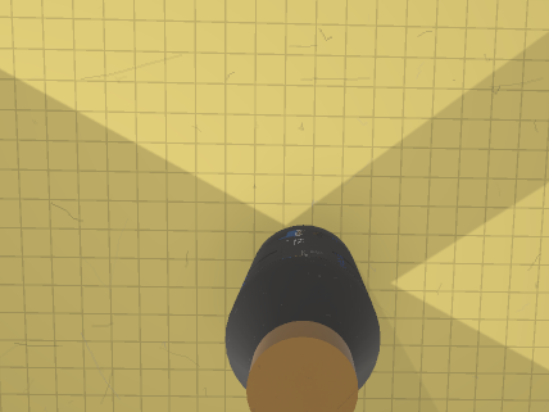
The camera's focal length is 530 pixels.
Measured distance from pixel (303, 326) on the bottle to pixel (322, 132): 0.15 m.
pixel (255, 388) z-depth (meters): 0.168
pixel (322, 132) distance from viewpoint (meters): 0.299
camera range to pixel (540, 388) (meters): 0.309
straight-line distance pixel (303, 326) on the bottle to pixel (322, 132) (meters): 0.15
